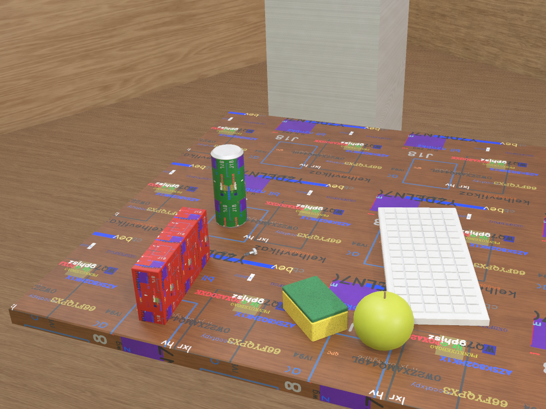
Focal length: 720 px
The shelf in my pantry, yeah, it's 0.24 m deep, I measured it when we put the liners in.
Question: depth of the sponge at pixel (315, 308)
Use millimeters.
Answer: About 948 mm

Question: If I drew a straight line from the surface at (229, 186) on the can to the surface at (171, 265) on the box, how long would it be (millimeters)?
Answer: About 225 mm

